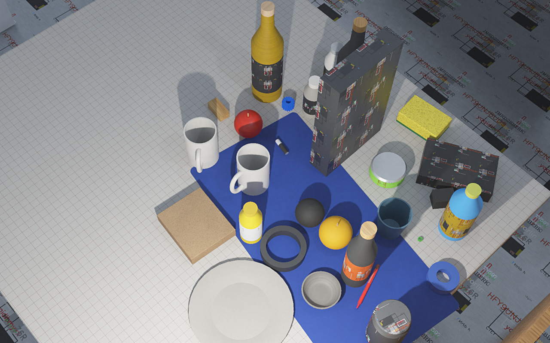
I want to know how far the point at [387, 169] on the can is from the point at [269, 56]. 0.38m
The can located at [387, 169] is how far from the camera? 1.57m
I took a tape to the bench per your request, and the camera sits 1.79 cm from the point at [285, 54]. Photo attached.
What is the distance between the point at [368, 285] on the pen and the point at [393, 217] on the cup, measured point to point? 0.18m
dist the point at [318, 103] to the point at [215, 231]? 0.36m
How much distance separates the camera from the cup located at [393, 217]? 1.53m
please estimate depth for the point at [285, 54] I think there's been a mix-up: it looks like 1.79m, not 1.79 cm.
